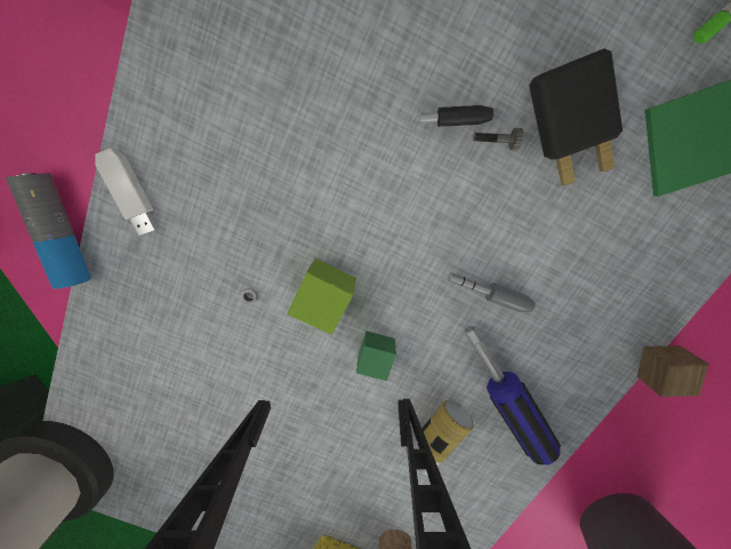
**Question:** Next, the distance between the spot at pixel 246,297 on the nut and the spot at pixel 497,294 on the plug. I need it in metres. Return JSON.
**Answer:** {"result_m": 0.168}

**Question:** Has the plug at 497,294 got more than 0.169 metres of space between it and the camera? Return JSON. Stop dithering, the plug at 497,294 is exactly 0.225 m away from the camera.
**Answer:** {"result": true}

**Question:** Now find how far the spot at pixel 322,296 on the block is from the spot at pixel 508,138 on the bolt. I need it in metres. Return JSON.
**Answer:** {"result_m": 0.14}

